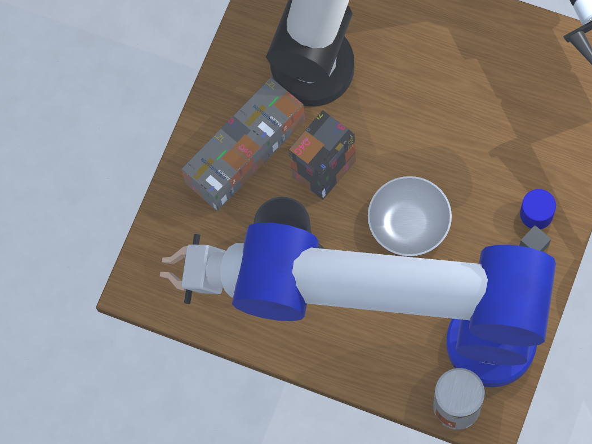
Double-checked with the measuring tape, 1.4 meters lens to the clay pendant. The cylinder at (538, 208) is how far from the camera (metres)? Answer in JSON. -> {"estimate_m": 2.65}
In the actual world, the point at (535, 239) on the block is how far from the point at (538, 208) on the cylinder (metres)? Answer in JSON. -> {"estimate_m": 0.05}
